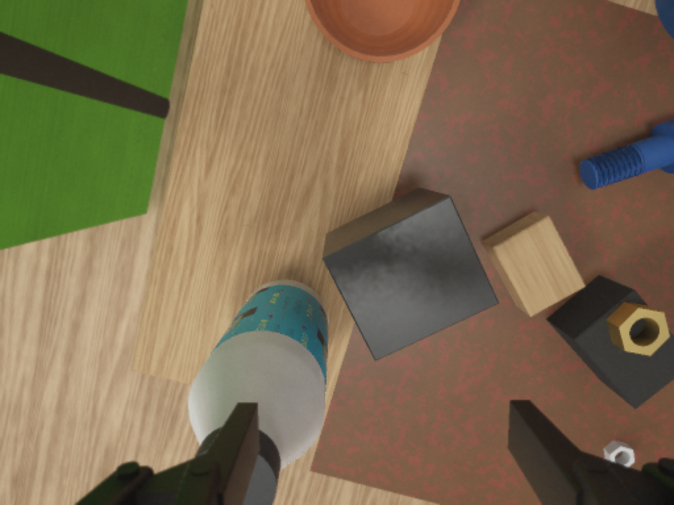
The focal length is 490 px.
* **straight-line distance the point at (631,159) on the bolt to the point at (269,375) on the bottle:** 24.3 centimeters
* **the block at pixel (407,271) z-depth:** 23.2 centimeters
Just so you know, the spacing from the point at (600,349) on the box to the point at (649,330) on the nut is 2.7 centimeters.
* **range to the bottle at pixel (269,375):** 18.8 centimeters
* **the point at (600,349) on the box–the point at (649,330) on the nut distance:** 2.7 centimeters
